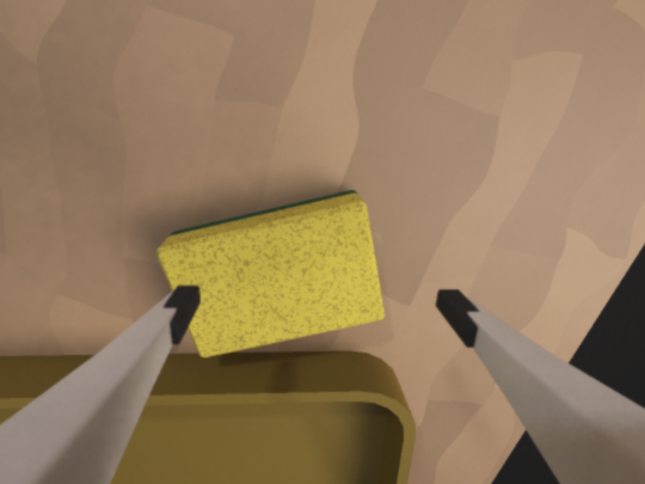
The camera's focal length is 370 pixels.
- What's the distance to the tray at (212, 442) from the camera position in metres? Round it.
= 0.24
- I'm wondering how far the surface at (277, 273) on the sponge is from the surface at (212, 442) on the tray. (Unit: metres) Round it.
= 0.15
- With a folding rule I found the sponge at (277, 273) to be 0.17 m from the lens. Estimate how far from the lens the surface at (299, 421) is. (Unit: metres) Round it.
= 0.23
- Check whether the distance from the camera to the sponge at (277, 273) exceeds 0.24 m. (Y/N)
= N
